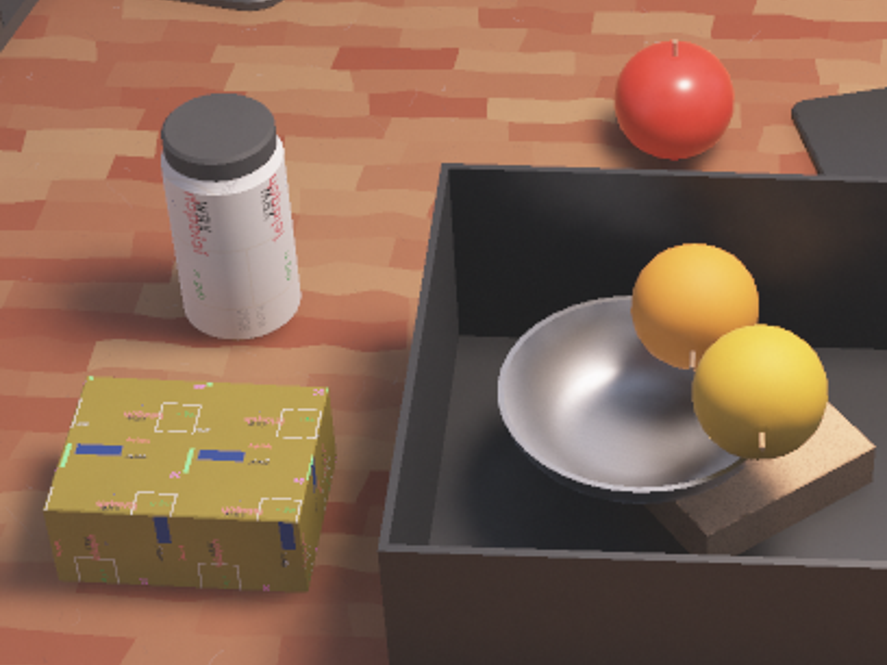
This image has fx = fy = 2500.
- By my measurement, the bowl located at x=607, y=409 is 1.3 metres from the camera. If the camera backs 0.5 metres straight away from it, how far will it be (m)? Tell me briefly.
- It works out to 1.8 metres.
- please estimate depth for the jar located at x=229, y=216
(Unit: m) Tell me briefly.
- That's 1.3 metres.
